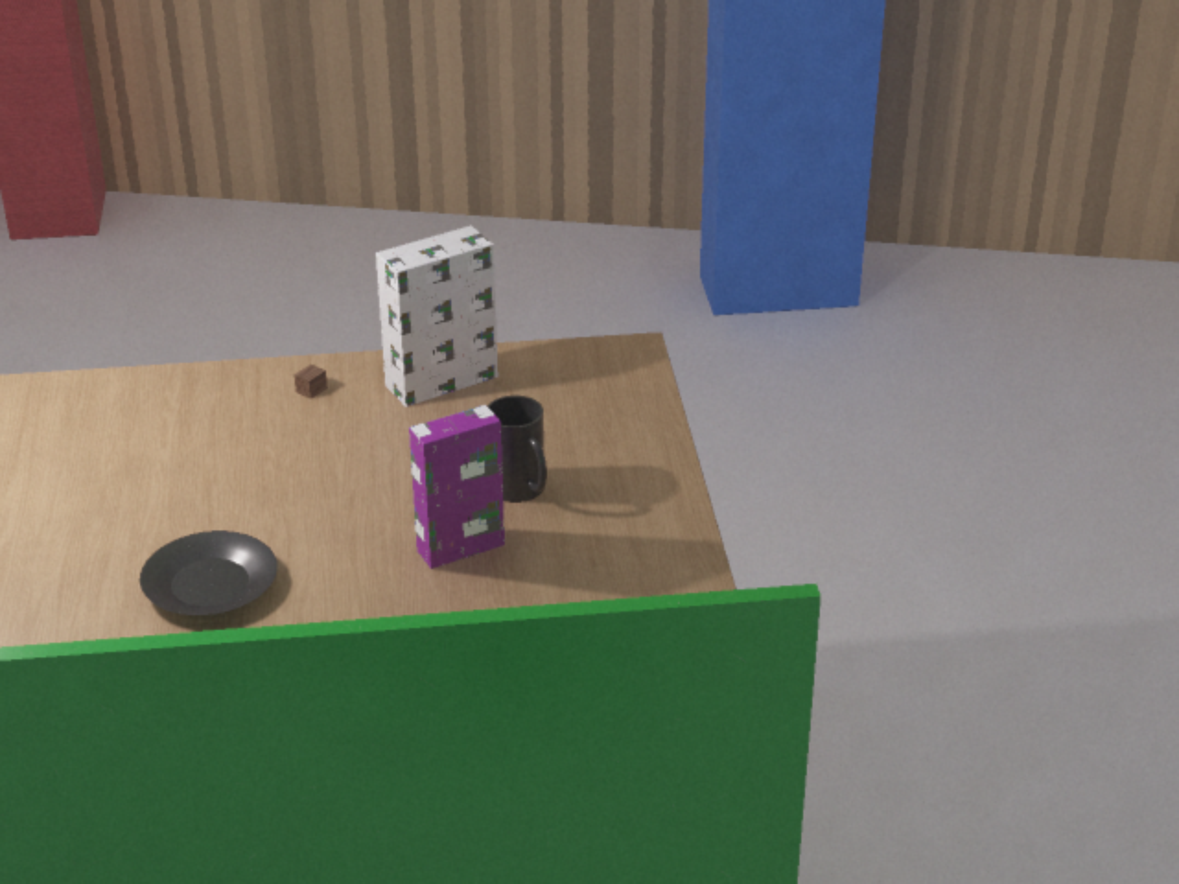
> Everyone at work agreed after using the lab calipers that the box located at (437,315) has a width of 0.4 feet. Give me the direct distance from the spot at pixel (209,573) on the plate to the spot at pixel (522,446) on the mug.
1.1 feet
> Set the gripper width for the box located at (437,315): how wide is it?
0.4 feet
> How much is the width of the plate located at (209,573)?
0.4 feet
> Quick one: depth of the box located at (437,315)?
6.9 feet
